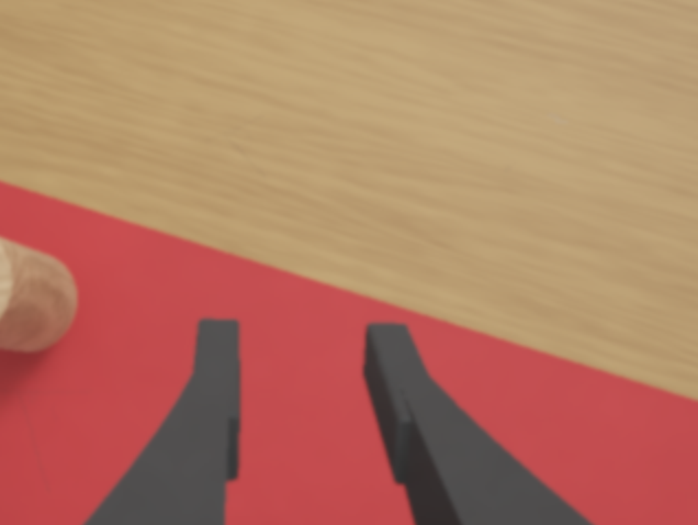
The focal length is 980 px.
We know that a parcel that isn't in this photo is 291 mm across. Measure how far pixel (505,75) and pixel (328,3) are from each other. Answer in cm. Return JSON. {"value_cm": 5.7}
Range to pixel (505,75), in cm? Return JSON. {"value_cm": 28.4}
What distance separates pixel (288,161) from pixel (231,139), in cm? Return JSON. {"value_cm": 1.9}
